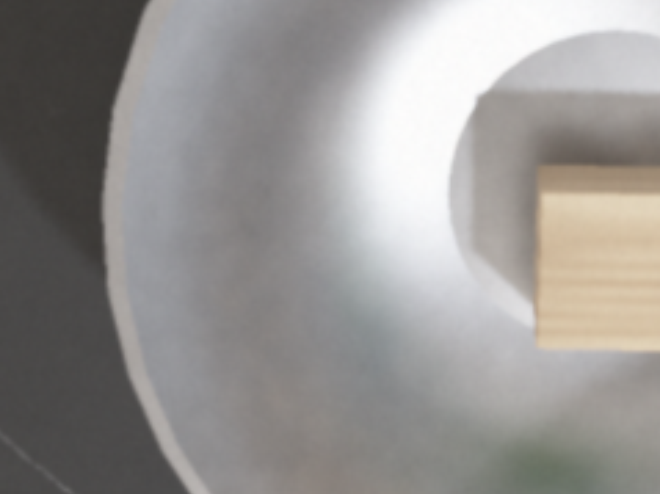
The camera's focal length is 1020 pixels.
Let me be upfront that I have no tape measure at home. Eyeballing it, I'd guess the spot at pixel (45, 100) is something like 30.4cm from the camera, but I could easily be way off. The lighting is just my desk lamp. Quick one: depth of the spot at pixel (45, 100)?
Approx. 24cm

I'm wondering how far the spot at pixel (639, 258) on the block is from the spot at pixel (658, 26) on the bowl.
Approx. 4.9cm

